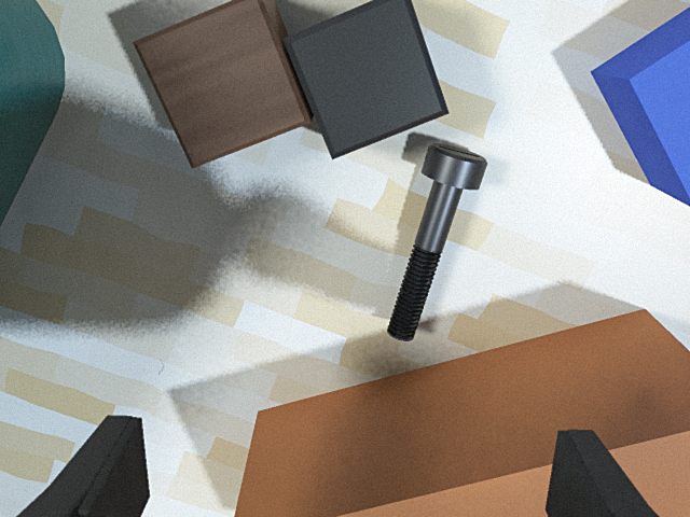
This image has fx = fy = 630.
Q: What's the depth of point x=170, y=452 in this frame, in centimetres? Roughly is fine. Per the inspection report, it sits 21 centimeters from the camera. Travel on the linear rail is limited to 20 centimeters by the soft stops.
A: 21 centimeters
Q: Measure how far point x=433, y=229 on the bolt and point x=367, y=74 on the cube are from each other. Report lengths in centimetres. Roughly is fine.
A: 5 centimeters
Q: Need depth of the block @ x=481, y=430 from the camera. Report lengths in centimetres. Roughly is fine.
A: 16 centimeters
